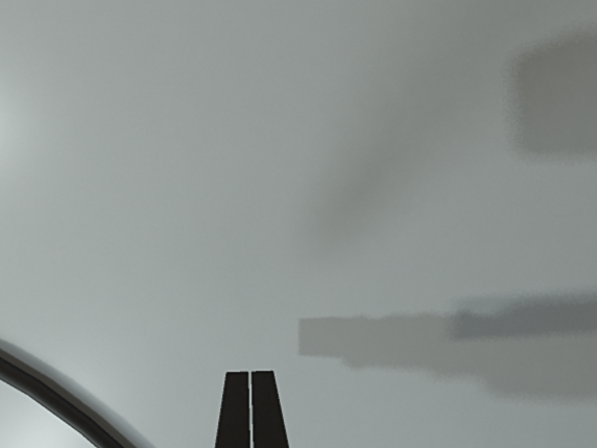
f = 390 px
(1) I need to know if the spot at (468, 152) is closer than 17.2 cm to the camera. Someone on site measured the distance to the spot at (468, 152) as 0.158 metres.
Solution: Yes
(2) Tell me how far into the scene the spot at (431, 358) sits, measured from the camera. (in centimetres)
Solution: Roughly 18.1 cm
